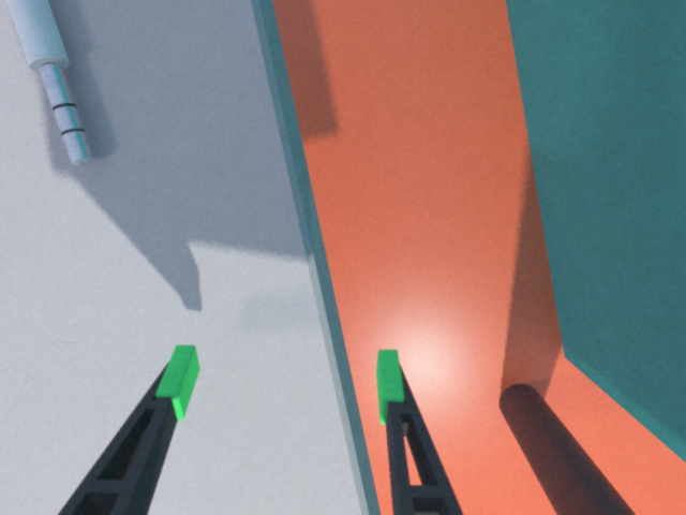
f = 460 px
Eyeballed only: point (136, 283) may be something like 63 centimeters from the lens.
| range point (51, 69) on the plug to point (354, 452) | 14.7 centimeters |
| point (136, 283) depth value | 14.8 centimeters |
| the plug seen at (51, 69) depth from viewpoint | 13.4 centimeters |
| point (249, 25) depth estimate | 13.5 centimeters |
